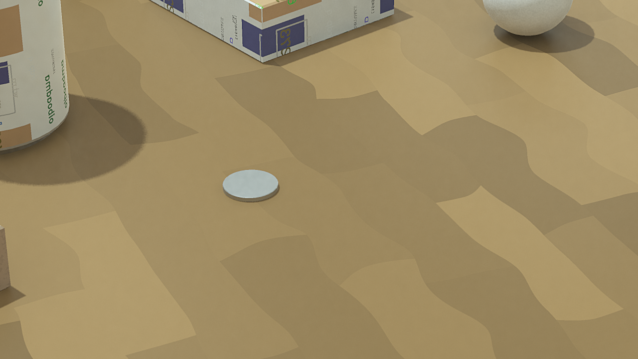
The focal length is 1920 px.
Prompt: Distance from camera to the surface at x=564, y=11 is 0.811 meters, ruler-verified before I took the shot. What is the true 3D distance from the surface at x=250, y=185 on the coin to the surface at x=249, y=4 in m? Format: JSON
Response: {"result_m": 0.113}

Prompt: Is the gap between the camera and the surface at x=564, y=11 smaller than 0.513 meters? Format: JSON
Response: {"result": false}

